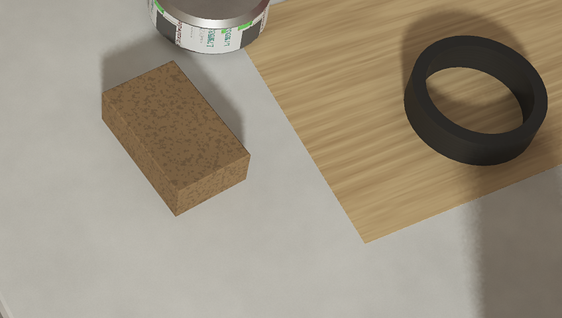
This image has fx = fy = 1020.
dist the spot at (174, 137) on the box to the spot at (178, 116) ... 0.017 meters.
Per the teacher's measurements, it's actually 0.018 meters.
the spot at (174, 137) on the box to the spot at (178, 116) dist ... 0.018 meters.
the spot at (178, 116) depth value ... 0.698 meters.
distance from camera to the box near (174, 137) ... 0.687 meters.
